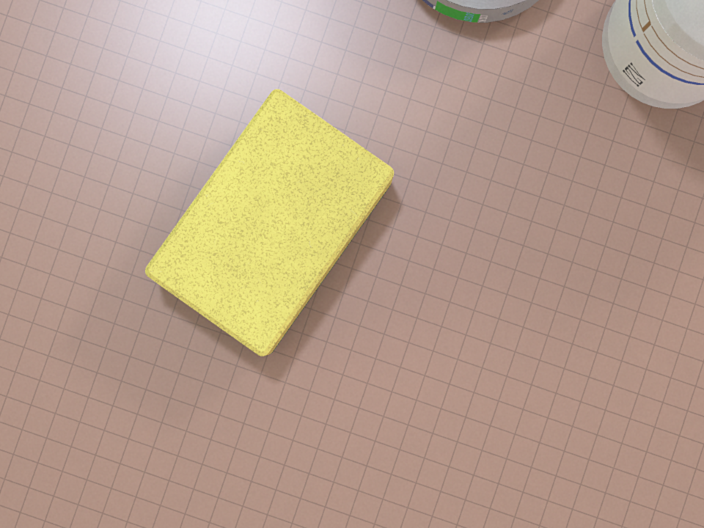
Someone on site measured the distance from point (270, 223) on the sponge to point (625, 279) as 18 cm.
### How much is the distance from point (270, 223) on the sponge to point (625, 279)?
The answer is 18 cm.

